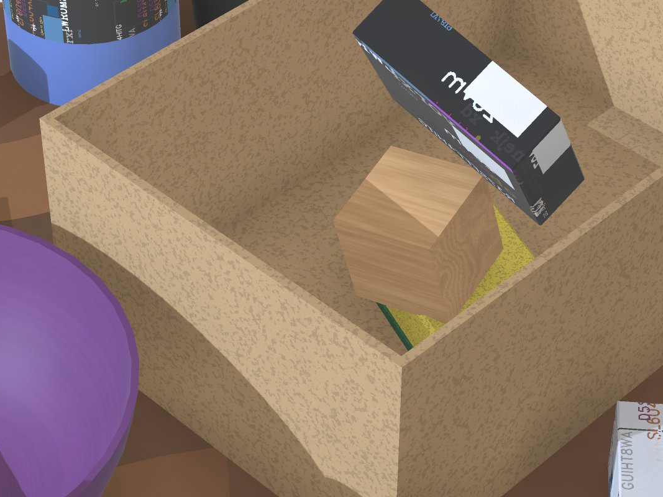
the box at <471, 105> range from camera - 30.9in
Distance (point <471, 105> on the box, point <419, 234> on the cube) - 2.9in
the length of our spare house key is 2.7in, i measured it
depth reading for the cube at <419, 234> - 33in
